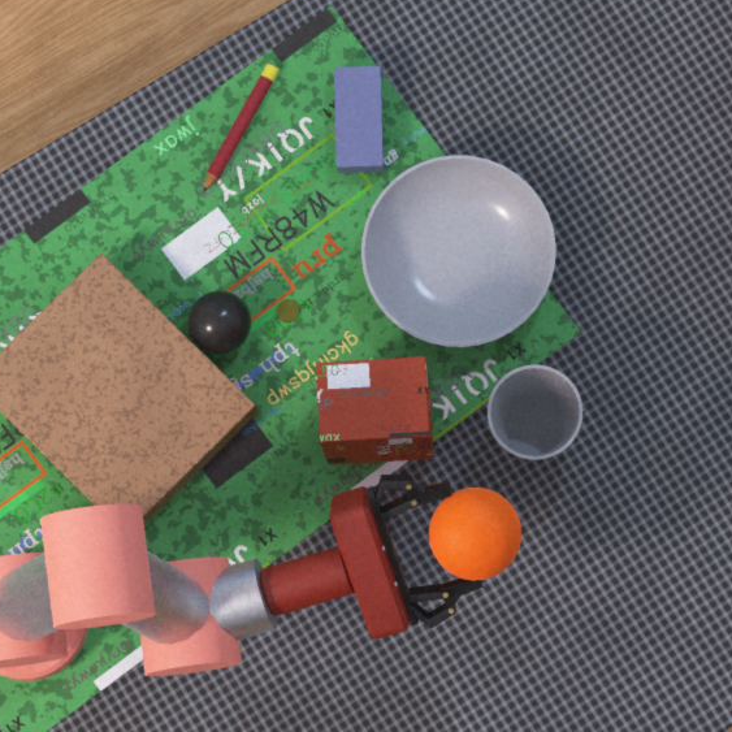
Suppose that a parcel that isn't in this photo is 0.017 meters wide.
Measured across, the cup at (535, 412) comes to 0.08 meters.
